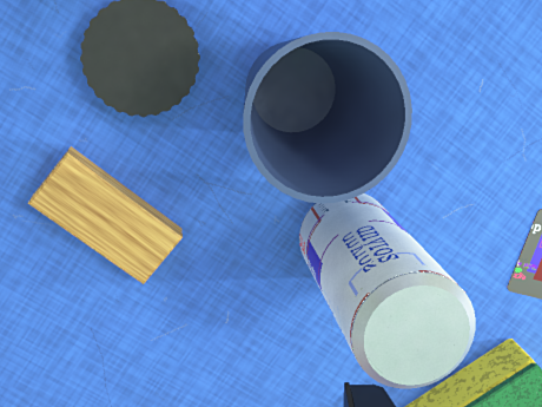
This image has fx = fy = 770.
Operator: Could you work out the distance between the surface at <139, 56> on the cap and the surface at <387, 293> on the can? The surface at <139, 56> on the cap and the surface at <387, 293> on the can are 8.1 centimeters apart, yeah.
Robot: 8.1 centimeters.
